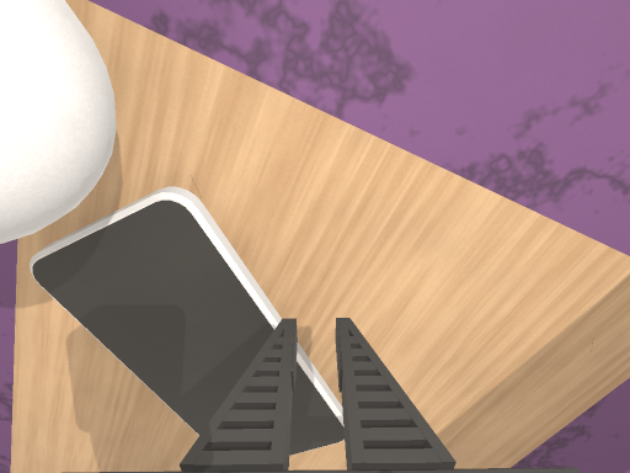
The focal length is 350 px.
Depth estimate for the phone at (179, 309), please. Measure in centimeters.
13.2 centimetres.
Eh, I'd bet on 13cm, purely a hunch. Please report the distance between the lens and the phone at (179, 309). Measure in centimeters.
13.2 centimetres.
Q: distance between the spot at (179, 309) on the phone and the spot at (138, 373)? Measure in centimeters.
4.3 centimetres.
